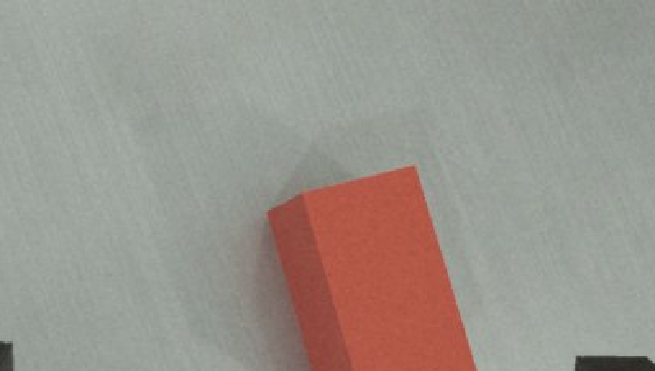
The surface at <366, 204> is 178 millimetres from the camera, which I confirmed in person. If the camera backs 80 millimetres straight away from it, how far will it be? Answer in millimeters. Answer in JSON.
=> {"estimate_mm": 258}
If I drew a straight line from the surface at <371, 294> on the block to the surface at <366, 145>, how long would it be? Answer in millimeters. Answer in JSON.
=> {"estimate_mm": 38}
